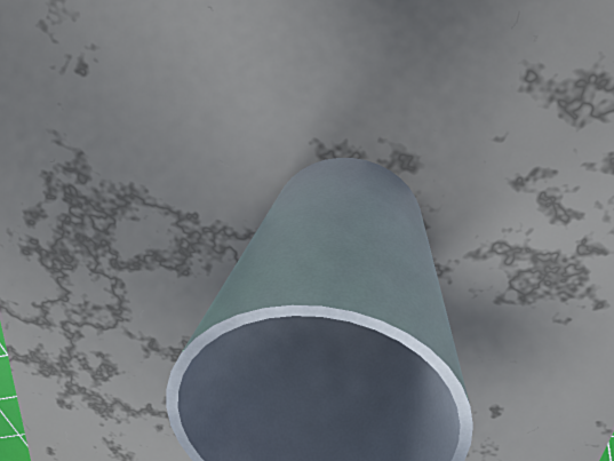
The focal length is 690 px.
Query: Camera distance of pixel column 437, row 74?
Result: Approximately 21.5 cm.
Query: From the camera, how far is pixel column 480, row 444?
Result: Approximately 30.2 cm.
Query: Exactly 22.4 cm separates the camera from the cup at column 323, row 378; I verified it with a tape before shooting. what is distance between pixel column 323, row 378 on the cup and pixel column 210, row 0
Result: Approximately 12.3 cm.
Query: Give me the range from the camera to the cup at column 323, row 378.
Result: 22.4 cm.
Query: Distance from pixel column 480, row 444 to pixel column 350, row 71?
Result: Approximately 17.8 cm.
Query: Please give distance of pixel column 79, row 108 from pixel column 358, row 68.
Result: Approximately 9.6 cm.
